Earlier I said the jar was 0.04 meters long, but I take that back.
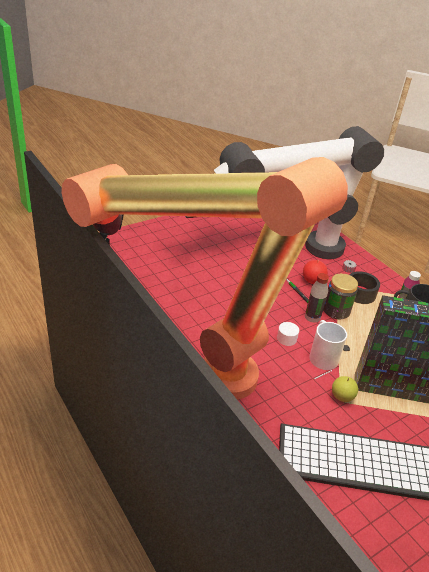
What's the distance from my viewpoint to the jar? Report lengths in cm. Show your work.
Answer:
True span ~ 12.6 cm
Opposite edges: (334, 318), (347, 274)
Span in the image = sqrt((347 - 334)**2 + (318 - 274)**2) = 46 px
Focal length ~ 570 px
Depth = focal length * true span / span in the image = 570 * 12.6 / 46 = 156.1 cm
